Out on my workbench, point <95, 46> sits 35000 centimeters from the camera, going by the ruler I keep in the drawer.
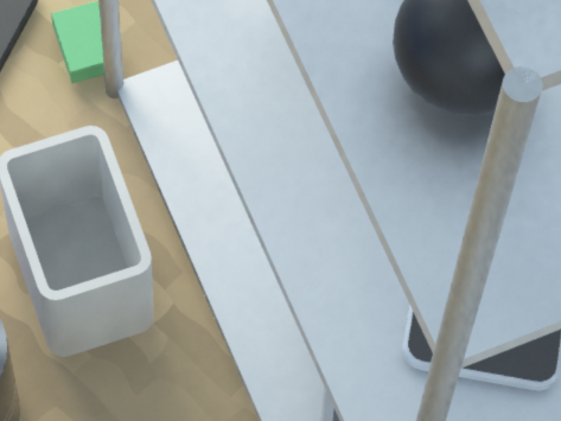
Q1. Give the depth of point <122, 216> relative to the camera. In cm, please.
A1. 133.3 centimeters

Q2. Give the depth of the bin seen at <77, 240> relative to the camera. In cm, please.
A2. 139.7 centimeters

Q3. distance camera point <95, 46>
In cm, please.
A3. It looks closer to 143.3 centimeters, so I'd double-check that 35000 centimeters.

